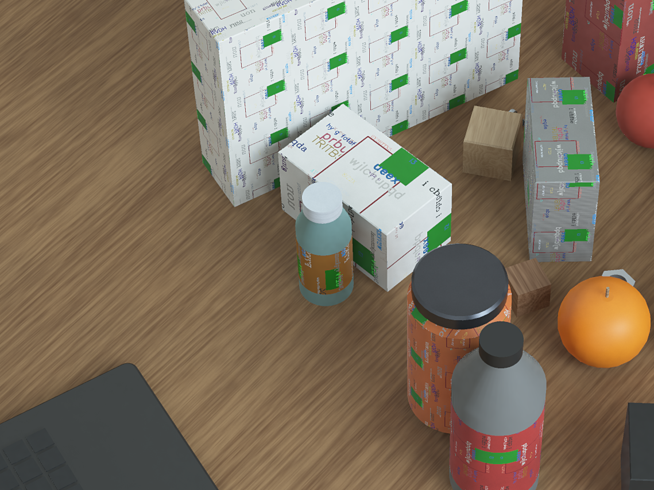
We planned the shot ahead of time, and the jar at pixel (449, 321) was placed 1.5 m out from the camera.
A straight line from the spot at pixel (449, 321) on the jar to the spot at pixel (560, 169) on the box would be 0.2 m long.
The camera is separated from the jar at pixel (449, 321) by 1.5 m.
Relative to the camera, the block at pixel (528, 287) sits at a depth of 1.66 m.
